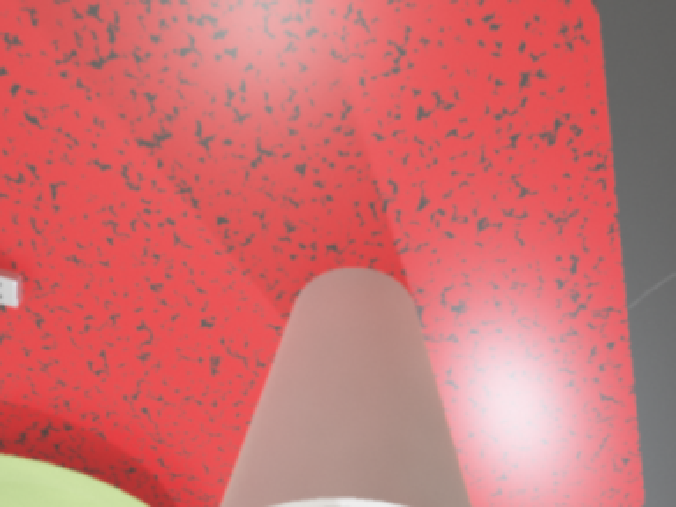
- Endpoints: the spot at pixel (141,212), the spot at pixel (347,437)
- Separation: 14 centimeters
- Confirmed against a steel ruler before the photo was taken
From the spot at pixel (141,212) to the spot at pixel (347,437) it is 14 centimeters.
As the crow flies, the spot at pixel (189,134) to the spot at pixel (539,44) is 13 centimeters.
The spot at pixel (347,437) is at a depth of 15 centimeters.
